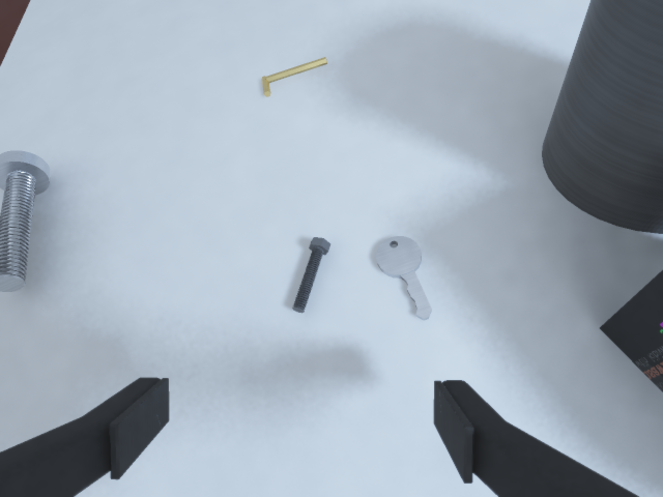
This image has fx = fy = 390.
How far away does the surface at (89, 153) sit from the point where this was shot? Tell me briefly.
In camera coordinates, the surface at (89, 153) has a depth of 0.286 meters.
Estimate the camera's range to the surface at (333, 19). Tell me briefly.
The depth of the surface at (333, 19) is 0.309 meters.
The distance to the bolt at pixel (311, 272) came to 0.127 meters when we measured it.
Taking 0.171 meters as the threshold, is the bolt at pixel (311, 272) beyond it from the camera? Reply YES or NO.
NO.
